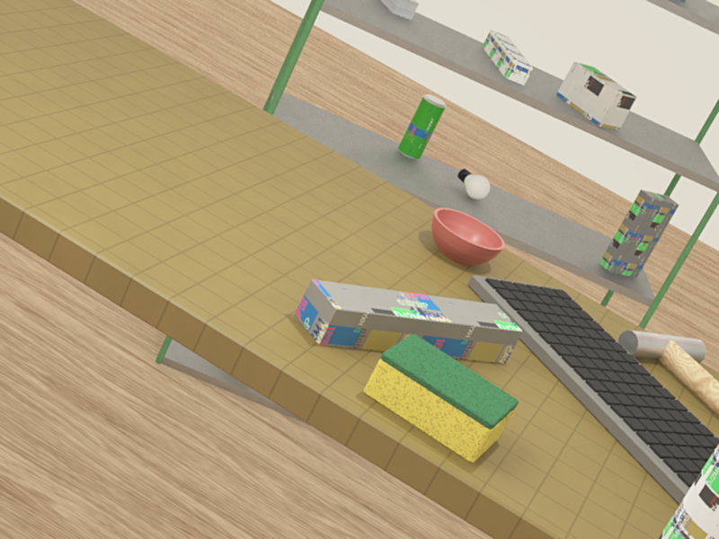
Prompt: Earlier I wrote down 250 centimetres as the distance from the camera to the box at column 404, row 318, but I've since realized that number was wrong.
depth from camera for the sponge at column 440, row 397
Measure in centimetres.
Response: 109.7 centimetres

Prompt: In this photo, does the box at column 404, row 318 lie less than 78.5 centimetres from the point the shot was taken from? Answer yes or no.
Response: no

